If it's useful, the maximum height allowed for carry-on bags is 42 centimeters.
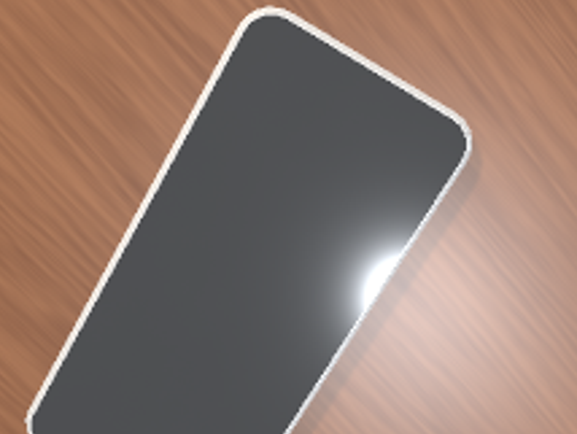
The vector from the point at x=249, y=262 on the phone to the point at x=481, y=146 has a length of 8 centimeters.
